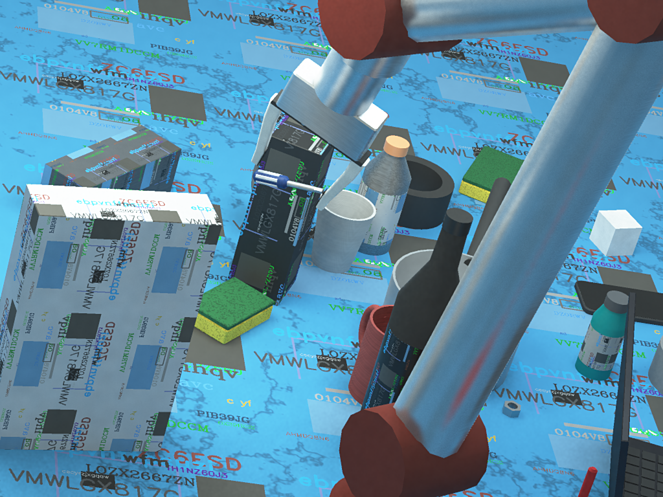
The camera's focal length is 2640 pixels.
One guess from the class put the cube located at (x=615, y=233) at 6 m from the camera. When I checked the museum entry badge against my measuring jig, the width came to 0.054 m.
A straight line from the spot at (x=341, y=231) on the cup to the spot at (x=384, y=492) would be 0.57 m long.
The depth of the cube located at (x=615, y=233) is 3.44 m.
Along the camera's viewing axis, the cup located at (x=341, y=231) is 3.2 m out.
